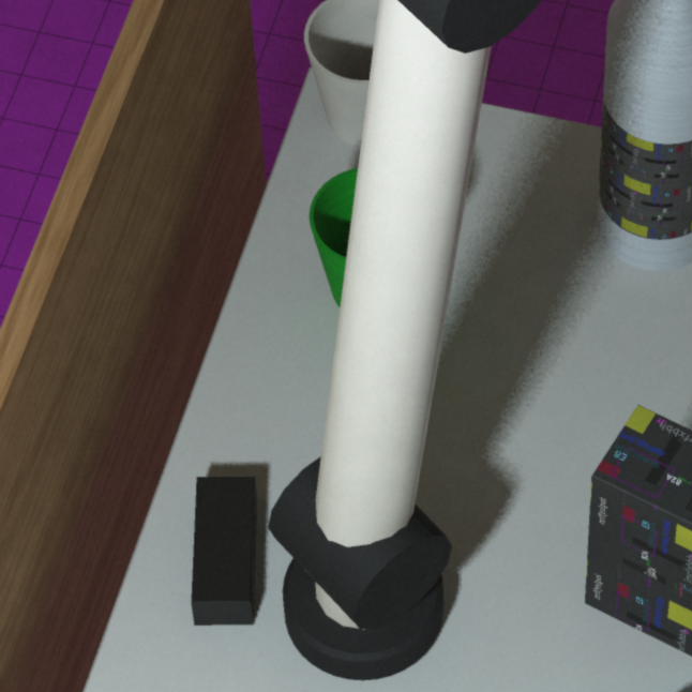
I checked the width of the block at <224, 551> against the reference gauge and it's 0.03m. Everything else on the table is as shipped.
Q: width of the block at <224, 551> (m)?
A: Edge to edge, the block at <224, 551> spans 0.03m.
